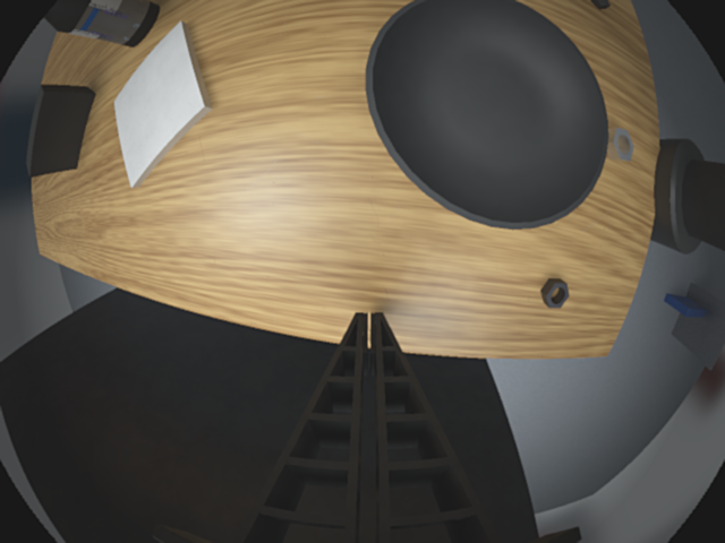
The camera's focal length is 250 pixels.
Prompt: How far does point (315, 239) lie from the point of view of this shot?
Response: Maybe 13.7 cm.

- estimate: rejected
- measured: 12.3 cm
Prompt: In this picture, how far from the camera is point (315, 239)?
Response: The camera is 12.3 cm from point (315, 239).

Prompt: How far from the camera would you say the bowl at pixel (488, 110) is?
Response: That's 8.7 cm.

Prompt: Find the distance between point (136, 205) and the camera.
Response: 13.4 cm.

